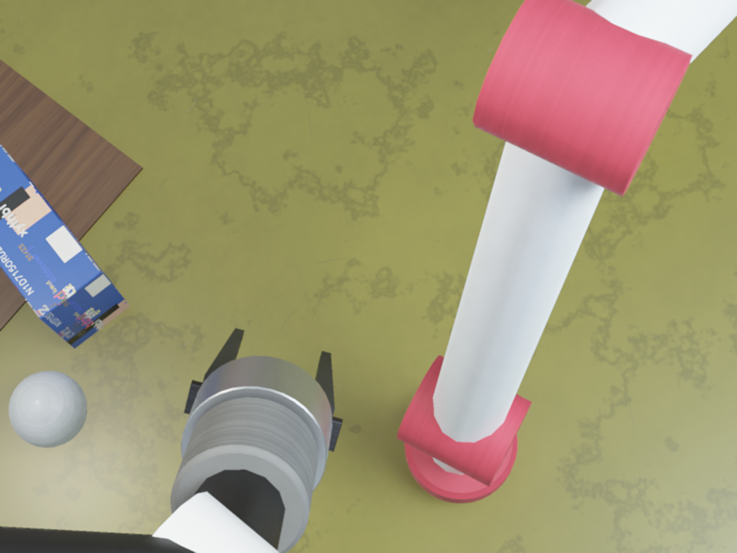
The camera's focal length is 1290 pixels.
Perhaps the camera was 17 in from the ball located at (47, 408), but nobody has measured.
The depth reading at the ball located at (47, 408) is 36.5 in.
